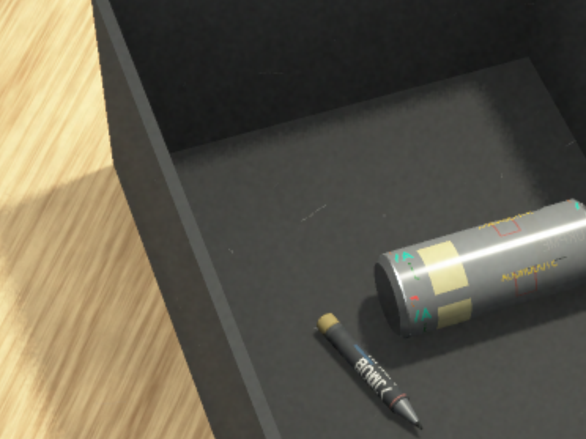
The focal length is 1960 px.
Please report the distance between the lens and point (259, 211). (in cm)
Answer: ~126 cm.
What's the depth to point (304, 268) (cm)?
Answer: ~123.2 cm.
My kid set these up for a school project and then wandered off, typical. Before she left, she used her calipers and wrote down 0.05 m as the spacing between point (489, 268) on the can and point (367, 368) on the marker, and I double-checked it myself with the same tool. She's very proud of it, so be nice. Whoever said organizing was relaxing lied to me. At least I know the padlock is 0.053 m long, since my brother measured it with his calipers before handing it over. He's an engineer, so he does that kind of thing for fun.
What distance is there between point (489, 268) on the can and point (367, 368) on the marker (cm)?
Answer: 5 cm.
